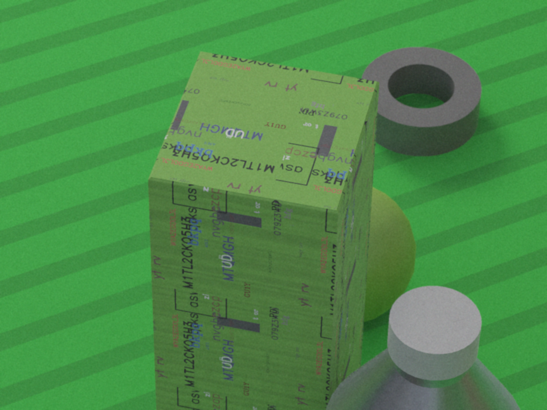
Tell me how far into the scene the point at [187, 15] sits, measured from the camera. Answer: roughly 1100 millimetres
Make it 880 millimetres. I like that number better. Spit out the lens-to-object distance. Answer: roughly 1100 millimetres
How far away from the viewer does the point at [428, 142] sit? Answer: roughly 1022 millimetres
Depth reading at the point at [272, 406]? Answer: roughly 793 millimetres
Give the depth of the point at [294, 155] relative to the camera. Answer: roughly 735 millimetres
